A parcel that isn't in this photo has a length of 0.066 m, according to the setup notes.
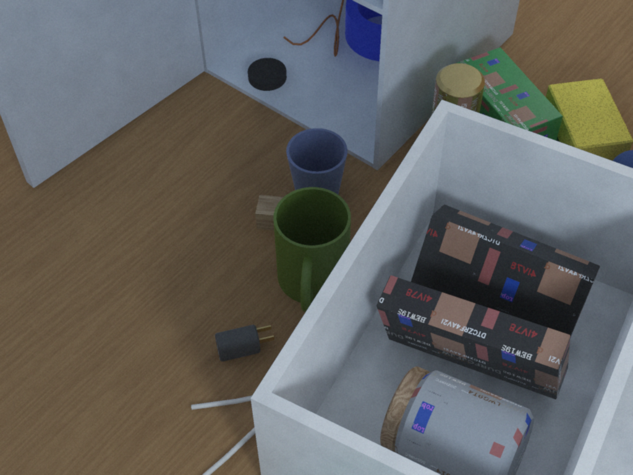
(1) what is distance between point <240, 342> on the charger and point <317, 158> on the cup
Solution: Approx. 0.251 m.
